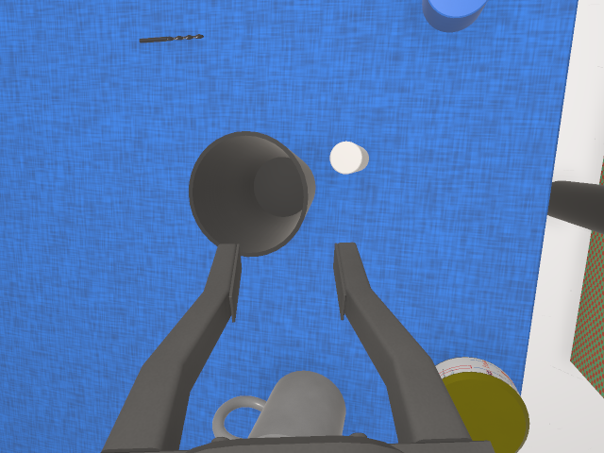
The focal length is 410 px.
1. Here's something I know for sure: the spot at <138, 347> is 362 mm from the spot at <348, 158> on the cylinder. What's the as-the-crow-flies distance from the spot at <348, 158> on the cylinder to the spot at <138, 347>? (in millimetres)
362 mm
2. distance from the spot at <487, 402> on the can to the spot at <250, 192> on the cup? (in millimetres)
About 304 mm
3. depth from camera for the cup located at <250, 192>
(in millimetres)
About 423 mm
